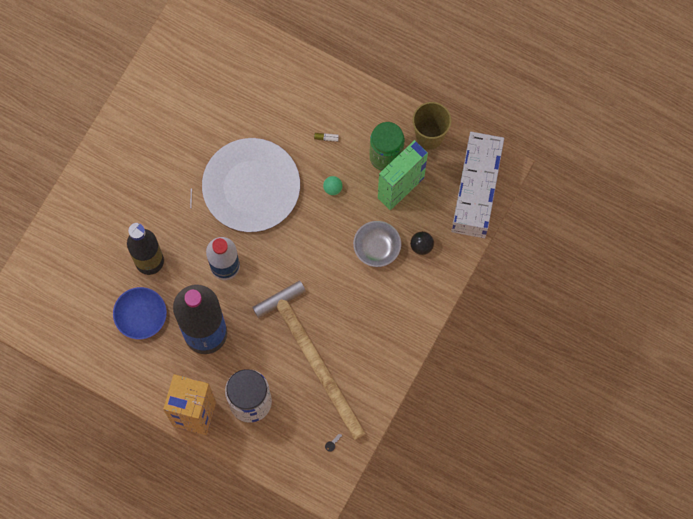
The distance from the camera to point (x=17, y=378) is 4.24 m.
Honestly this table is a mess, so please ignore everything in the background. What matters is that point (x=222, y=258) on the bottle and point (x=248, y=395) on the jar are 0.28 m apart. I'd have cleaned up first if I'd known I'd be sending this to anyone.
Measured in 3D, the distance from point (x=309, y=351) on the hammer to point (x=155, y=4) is 1.32 m.
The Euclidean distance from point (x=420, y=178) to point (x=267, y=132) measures 0.33 m.
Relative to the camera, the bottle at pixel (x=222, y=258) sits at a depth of 3.47 m.
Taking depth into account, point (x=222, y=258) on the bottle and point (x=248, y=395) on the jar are 0.28 m apart.
